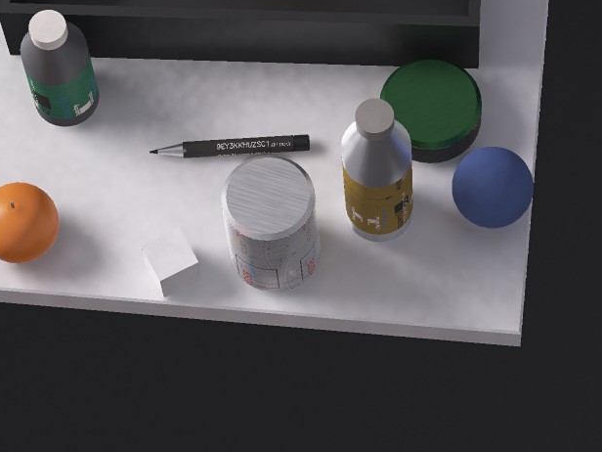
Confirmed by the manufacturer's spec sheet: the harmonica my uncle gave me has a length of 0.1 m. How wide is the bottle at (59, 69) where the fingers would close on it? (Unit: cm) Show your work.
Depth ≈ 221.2 cm
Edges: (26, 76), (90, 59)
Size in the image = √((90 - 26)² + (76 - 59)²) = 66 px
Focal length ≈ 2710 px
Physical size = depth × size in the image / focal length = 221.2 × 66 / 2710 = 5.4 cm
